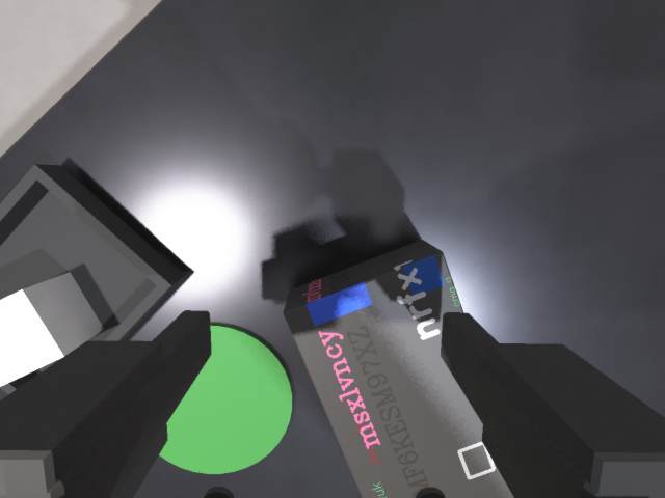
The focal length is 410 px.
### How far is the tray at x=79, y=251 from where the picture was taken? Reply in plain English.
In camera coordinates, the tray at x=79, y=251 has a depth of 213 millimeters.

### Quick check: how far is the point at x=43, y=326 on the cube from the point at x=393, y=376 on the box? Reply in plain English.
Between the point at x=43, y=326 on the cube and the point at x=393, y=376 on the box, the distance is 159 millimeters.

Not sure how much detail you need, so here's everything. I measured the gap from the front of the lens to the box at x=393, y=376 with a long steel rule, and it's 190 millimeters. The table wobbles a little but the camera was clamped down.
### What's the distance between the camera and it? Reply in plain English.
The box at x=393, y=376 sits 190 millimeters from the camera.

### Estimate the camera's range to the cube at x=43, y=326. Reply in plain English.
The cube at x=43, y=326 sits 183 millimeters from the camera.

